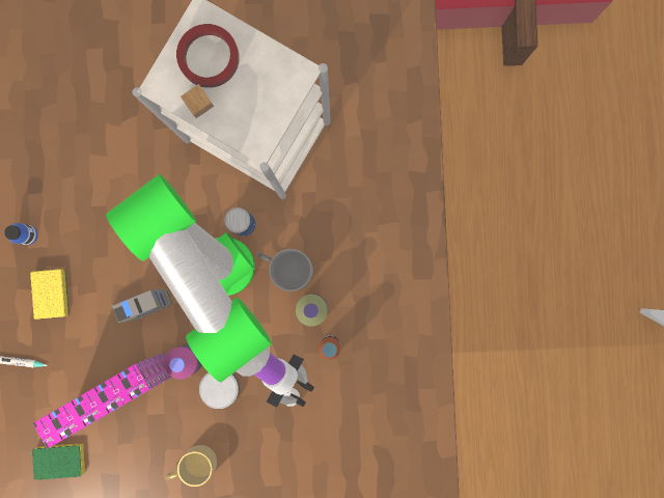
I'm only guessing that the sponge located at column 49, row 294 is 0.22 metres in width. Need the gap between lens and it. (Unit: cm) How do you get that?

Real span ≈ 7.4 cm
Edge pixels: (33, 295), (67, 292)
Span in the image = sqrt((67 - 33)^2 + (295 - 292)^2) = 34 px
Focal length ≈ 920 px
Distance = focal length * real span / span in the image = 920 * 7.4 / 34 = 200.2 cm
